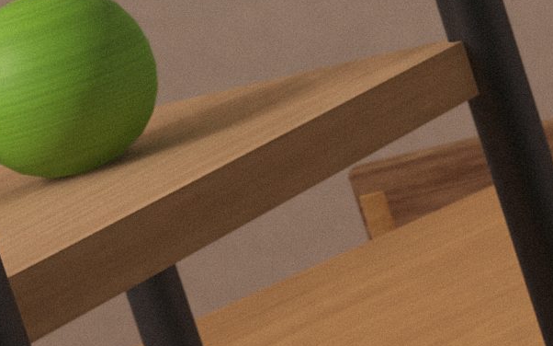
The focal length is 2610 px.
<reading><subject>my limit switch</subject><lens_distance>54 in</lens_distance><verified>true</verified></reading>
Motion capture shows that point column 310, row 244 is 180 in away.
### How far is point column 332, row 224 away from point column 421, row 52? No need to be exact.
Roughly 145 in

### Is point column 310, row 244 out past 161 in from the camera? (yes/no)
Yes

